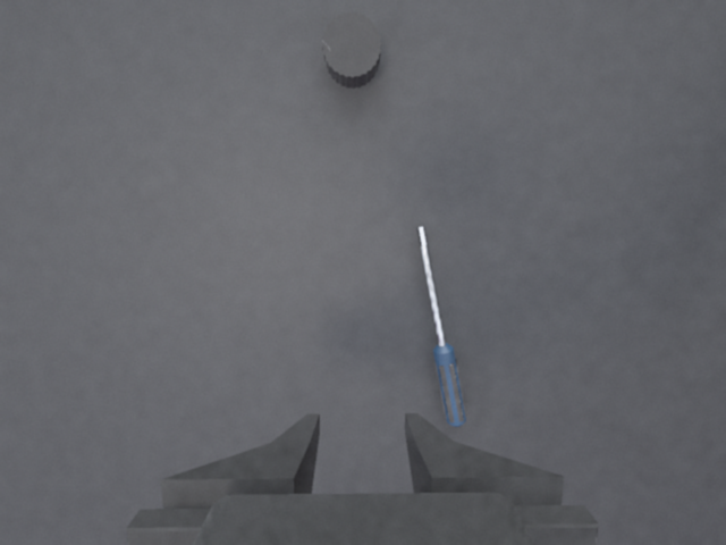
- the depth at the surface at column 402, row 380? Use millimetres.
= 214
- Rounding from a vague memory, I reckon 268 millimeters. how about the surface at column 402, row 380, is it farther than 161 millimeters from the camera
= yes
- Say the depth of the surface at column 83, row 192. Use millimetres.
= 193
